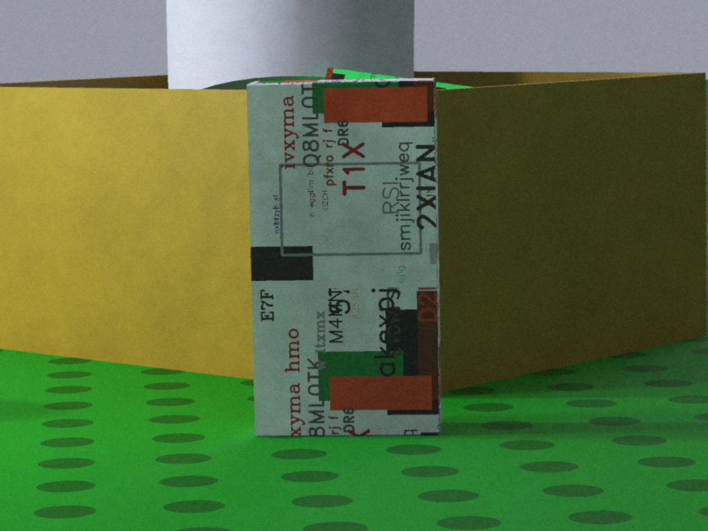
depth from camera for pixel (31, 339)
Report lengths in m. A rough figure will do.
1.5
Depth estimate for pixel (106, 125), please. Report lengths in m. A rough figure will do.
1.5
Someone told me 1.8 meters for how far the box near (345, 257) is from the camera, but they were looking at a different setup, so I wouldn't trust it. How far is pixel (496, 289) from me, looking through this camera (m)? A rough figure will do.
1.4
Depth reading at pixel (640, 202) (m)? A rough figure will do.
1.5
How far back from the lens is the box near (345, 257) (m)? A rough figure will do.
1.2
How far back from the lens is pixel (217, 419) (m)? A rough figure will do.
1.3
